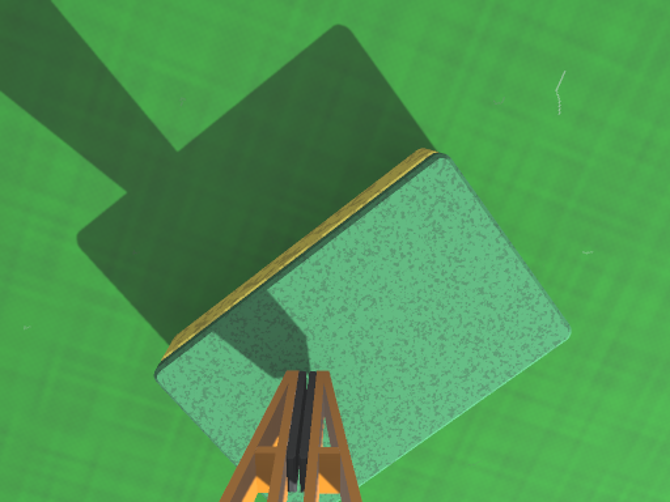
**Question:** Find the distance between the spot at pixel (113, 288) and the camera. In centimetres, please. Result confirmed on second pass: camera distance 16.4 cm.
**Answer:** 16.4 cm

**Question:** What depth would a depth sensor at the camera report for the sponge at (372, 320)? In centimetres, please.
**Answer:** approx. 14.4 cm

